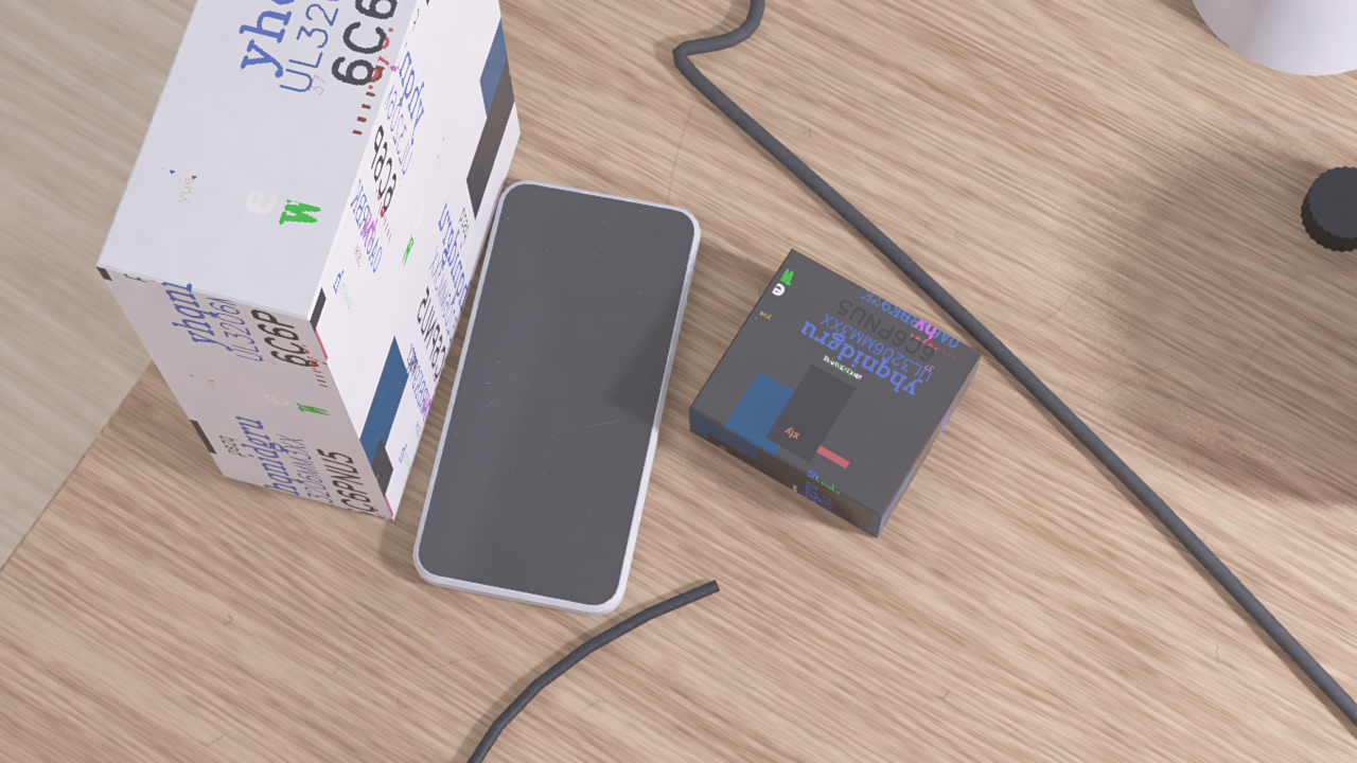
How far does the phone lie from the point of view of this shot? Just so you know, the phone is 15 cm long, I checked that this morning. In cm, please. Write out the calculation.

Physical size ≈ 15.0 cm (your figure)
Edge pixels: (512, 600), (600, 192)
Size in pixels = sqrt((600 - 512)^2 + (600 - 192)^2) = 417 px
Focal length ≈ 2490 px
Distance = focal length * physical size / size in pixels = 2490 * 15.0 / 417 = 89.6 cm
